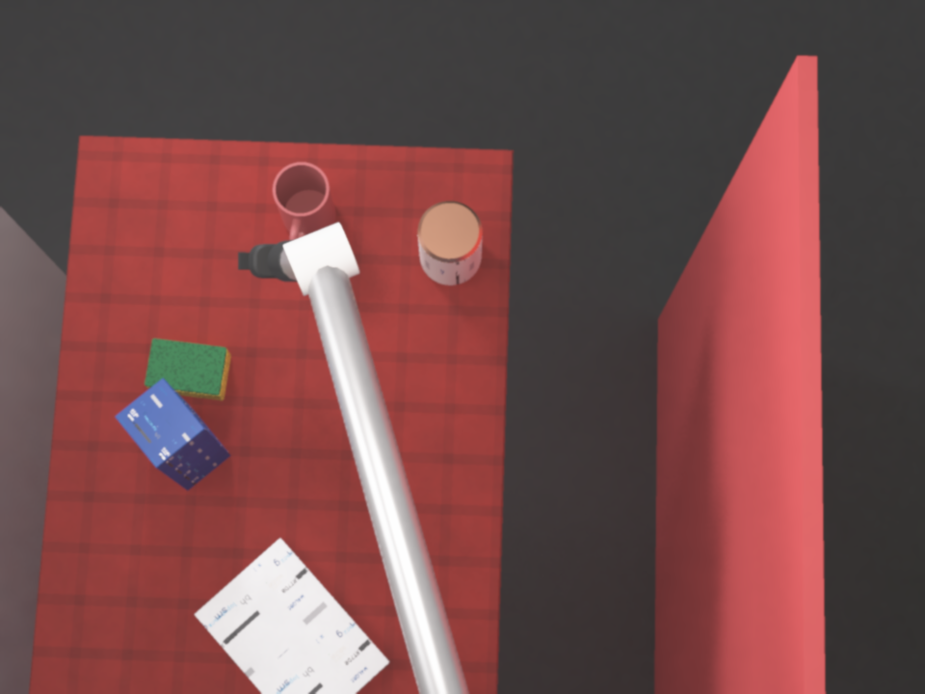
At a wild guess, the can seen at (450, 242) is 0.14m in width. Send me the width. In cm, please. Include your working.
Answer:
Depth ≈ 180.8 cm
Edges: (418, 242), (481, 242)
Apparent size = 481 − 418 = 63 px
Focal length ≈ 1590 px
Actual size = depth × apparent size / focal length = 180.8 × 63 / 1590 = 7.2 cm
